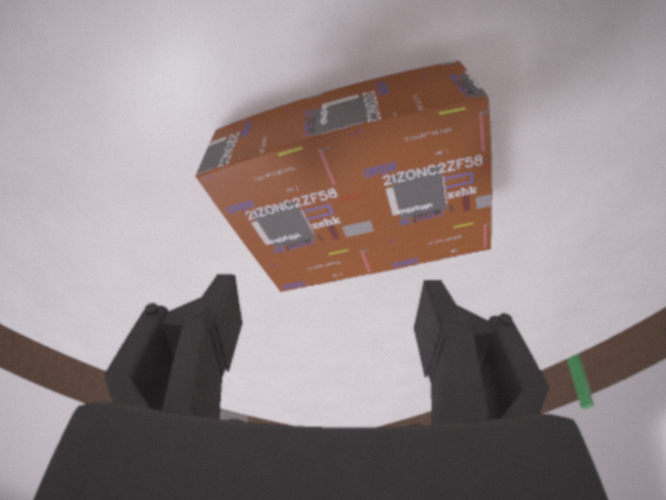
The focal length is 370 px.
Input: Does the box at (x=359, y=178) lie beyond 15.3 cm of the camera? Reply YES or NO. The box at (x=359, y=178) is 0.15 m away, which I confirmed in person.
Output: NO
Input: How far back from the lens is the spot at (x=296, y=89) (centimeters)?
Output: 16 cm
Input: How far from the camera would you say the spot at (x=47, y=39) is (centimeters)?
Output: 12.2 cm
